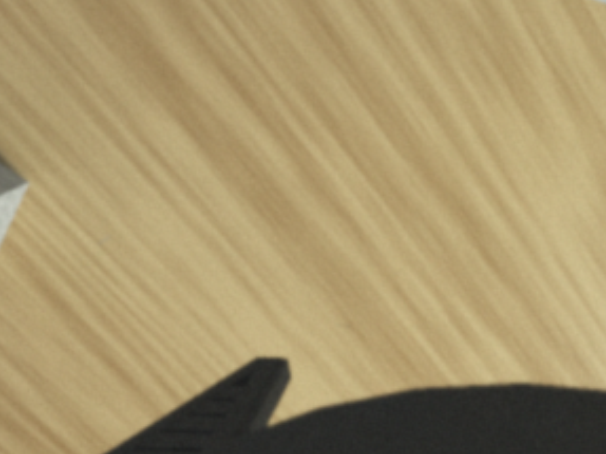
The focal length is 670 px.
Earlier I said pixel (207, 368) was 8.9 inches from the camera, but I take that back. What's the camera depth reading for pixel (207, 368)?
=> Its depth is about 7.6 inches.
